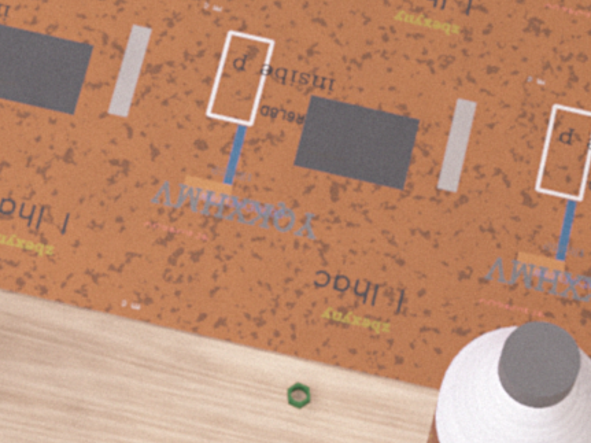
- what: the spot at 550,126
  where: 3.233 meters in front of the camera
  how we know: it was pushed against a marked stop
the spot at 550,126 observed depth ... 3.233 meters
